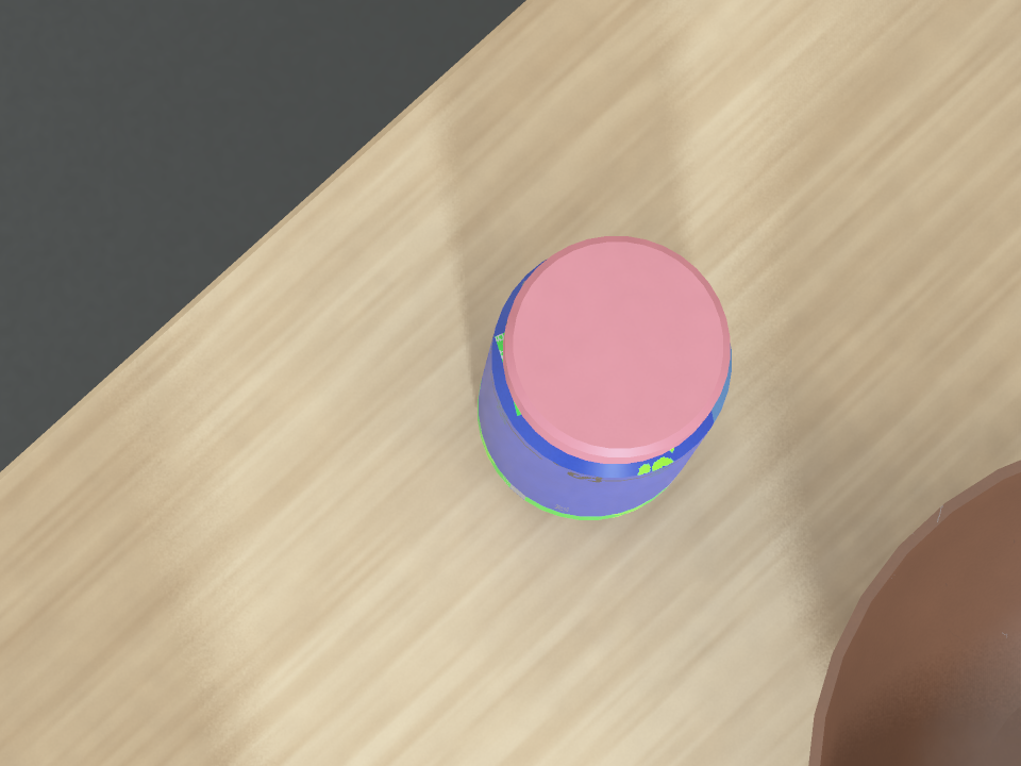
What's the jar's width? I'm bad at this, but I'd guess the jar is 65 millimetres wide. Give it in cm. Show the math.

Distance from the camera ≈ 88.2 cm
Edges: (492, 341), (717, 416)
Apparent span = √((717 - 492)² + (416 - 341)²) = 237 px
Focal length ≈ 3430 px
Real span = distance from the camera · apparent span / focal length = 88.2 · 237 / 3430 = 6.1 cm
